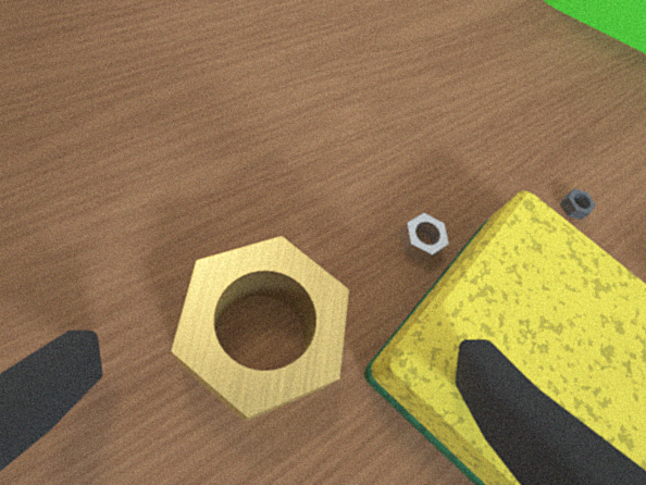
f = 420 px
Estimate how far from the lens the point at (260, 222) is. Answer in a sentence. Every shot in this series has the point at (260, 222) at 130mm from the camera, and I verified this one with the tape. The depth is 130mm.
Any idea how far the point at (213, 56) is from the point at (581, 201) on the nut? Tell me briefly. 145mm
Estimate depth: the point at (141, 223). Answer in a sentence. The camera is 122mm from the point at (141, 223).
